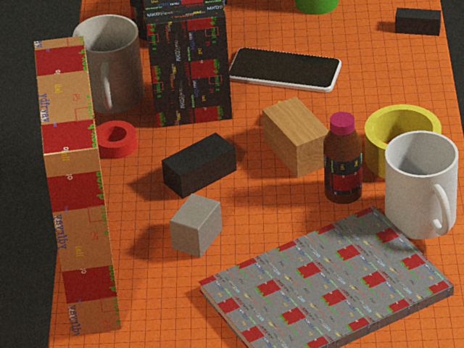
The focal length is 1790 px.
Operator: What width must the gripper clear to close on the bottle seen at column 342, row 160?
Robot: about 5 cm
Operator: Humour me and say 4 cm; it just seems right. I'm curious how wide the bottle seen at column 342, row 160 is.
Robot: about 5 cm
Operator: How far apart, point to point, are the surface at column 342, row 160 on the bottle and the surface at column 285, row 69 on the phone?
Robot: about 29 cm
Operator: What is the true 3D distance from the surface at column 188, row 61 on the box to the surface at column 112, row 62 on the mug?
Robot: about 11 cm
